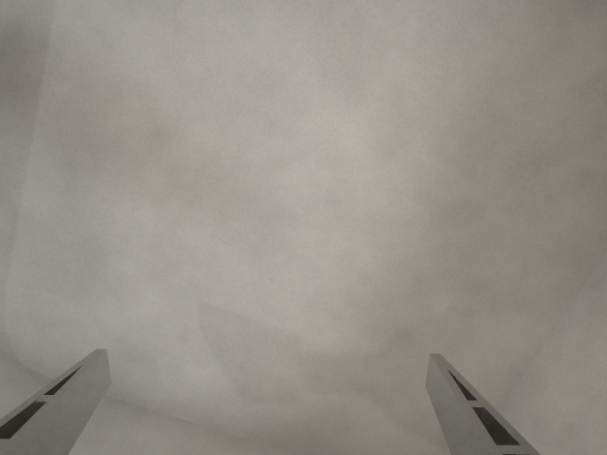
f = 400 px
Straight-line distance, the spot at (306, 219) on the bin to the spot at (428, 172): 5.6 centimetres.
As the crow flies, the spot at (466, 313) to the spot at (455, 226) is 4.4 centimetres.
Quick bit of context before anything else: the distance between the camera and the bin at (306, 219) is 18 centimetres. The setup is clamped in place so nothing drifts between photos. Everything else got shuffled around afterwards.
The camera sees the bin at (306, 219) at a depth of 18 centimetres.
